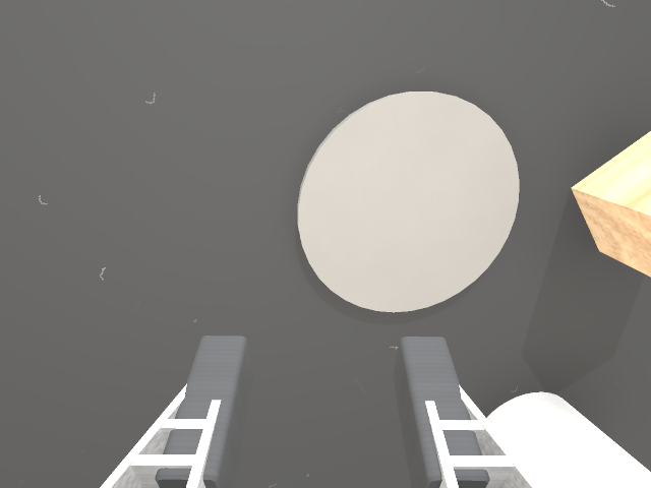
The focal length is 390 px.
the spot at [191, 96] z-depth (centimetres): 12.9
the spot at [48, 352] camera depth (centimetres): 15.6
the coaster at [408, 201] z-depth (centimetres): 15.2
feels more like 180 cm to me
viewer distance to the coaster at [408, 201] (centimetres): 15.2
